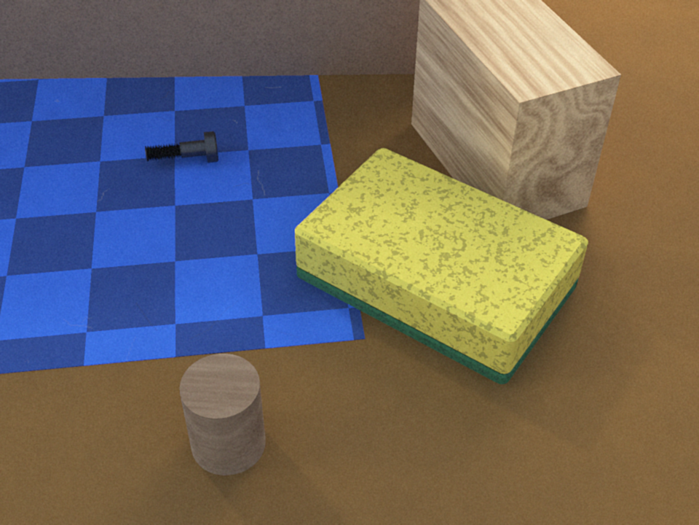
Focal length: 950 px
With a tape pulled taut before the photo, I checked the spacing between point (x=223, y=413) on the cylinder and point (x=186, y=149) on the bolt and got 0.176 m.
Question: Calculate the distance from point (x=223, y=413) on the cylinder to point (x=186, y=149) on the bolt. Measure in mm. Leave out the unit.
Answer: 176

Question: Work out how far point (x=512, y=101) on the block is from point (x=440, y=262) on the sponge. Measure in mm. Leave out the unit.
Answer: 71

